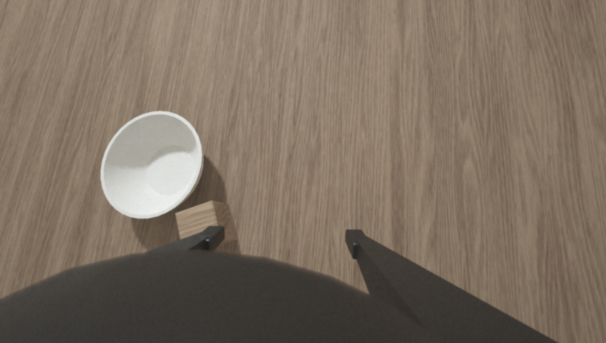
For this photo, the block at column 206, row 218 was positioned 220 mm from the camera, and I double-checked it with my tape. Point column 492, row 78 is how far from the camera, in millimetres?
244

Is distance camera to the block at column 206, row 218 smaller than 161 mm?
No.

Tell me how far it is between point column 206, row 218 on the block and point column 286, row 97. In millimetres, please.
142

